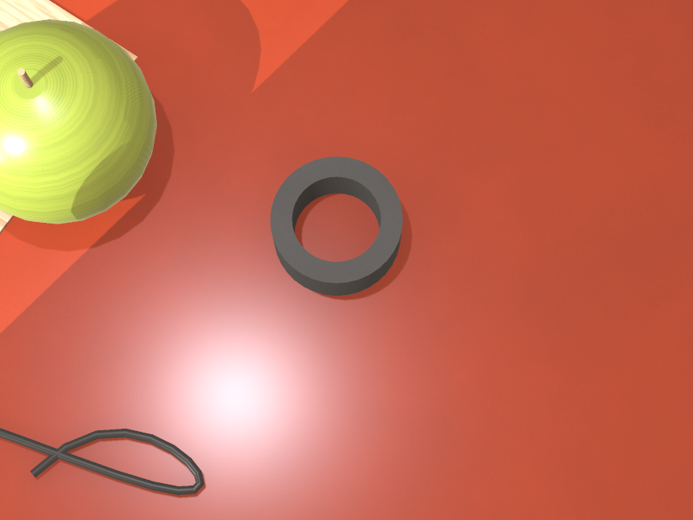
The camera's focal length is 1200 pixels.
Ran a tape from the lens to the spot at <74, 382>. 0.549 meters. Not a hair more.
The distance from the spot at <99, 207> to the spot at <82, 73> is 0.061 meters.
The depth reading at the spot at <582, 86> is 0.586 meters.
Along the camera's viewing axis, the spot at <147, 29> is 0.595 meters out.
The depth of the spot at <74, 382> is 0.549 meters.
